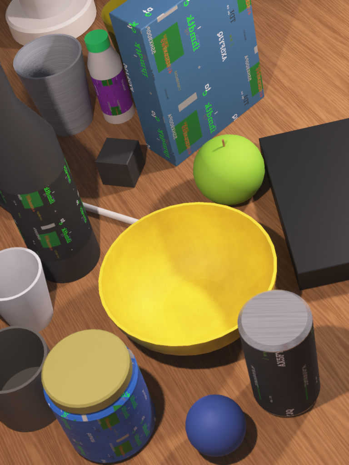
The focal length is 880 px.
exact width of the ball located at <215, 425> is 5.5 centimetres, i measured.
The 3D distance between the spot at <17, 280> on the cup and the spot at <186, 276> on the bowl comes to 18.5 centimetres.
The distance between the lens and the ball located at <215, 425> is 78.2 centimetres.
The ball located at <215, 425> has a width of 5.5 centimetres.
